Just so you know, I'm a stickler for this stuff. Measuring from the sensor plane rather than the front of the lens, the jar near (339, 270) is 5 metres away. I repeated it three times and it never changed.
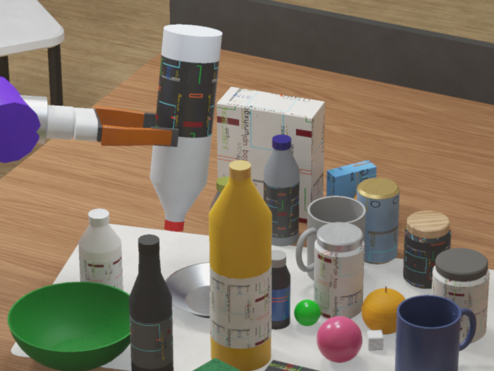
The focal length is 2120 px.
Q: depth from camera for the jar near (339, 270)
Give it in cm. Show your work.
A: Distance = 500.0 cm (from the question)
There's nothing to calculate: the depth is 500.0 cm.
